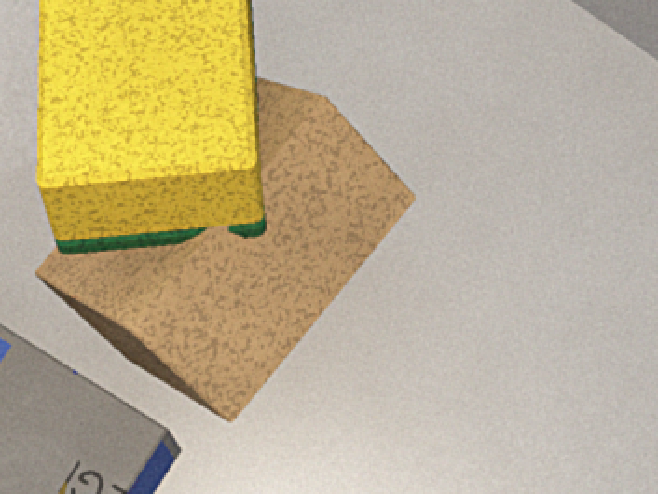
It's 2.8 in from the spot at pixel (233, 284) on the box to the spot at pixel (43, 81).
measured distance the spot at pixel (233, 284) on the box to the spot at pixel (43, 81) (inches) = 2.8
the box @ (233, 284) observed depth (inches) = 19.7
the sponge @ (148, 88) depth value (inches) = 19.2
